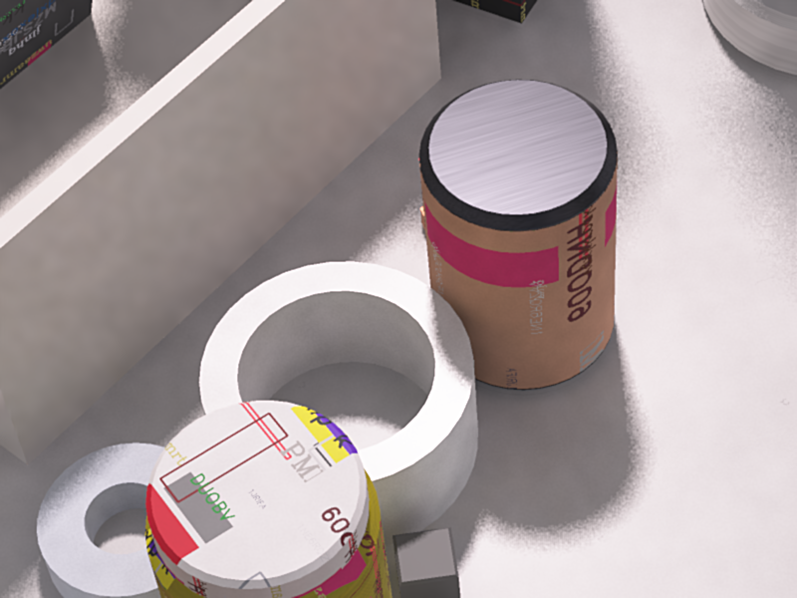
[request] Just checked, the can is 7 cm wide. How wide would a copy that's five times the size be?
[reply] That comes to 35 cm.
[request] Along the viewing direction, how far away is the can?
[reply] The can is at a depth of 79 cm.
